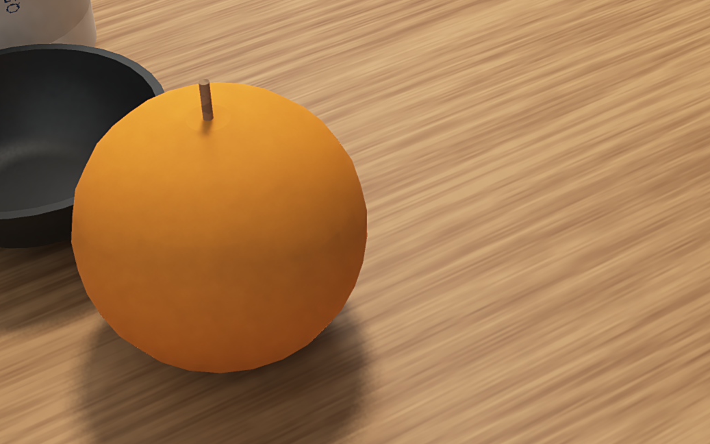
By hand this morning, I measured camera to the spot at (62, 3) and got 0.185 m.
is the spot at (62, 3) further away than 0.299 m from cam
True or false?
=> False.
